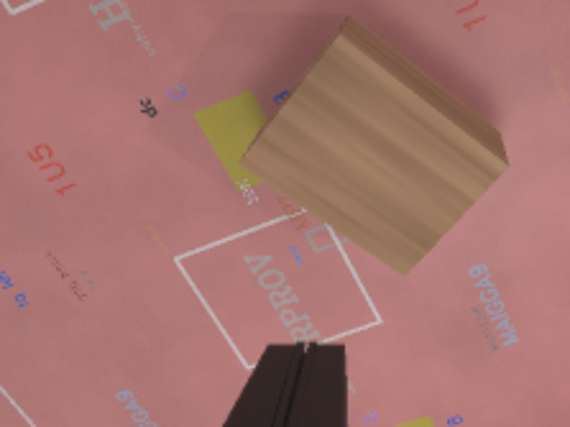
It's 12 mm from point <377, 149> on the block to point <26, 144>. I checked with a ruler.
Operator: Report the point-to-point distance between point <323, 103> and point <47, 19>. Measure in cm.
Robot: Approximately 10 cm.
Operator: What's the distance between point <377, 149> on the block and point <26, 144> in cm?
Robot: 12 mm can't be right. It looks like about 12 cm.
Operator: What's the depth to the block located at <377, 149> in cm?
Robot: The camera is 20 cm from the block located at <377, 149>.
